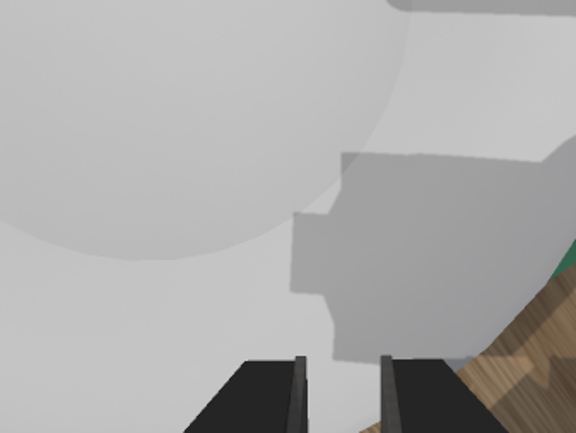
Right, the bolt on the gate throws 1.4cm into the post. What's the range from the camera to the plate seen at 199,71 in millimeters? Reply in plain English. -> It's 173 mm away.
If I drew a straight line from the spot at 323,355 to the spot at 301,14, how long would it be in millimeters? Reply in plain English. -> ~79 mm
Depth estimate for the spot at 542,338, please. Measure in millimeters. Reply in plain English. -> The spot at 542,338 sits about 192 mm away.
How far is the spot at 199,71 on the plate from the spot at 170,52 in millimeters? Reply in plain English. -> 8 mm
